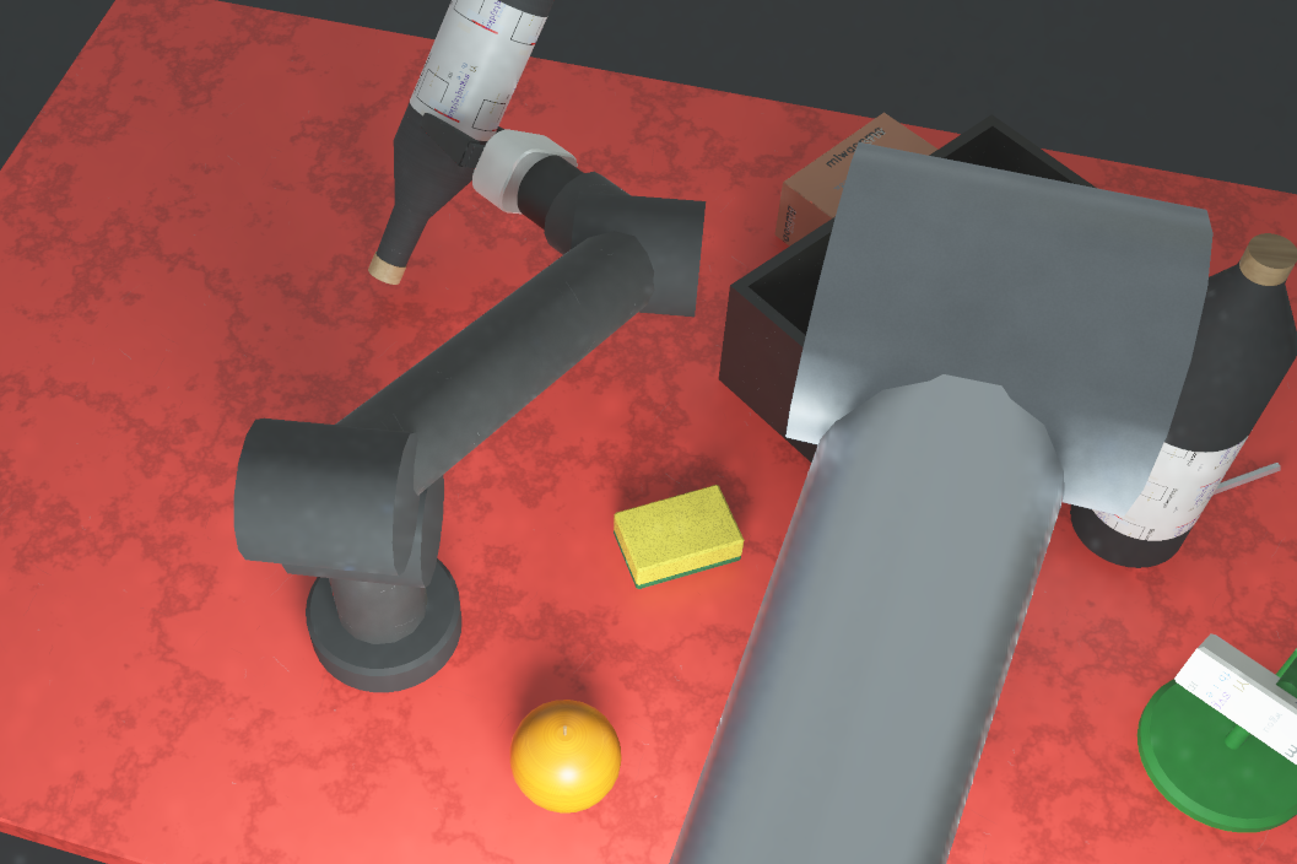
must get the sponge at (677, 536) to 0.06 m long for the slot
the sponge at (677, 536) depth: 1.2 m
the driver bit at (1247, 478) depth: 1.24 m
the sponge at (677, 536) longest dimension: 0.09 m
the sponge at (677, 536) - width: 0.06 m
